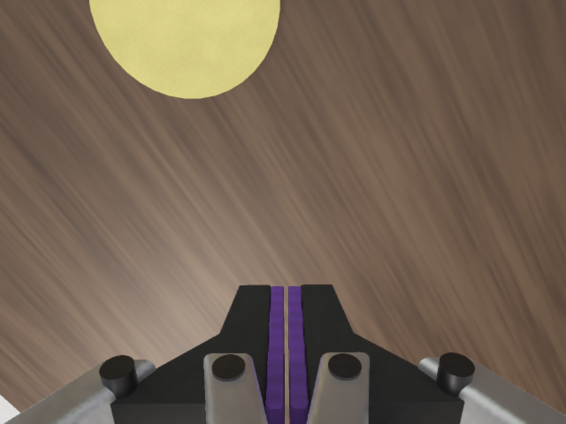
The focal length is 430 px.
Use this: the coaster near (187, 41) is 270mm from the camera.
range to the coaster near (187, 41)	270mm
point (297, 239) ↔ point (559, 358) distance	250mm
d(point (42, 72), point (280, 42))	157mm
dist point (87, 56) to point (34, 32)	35mm
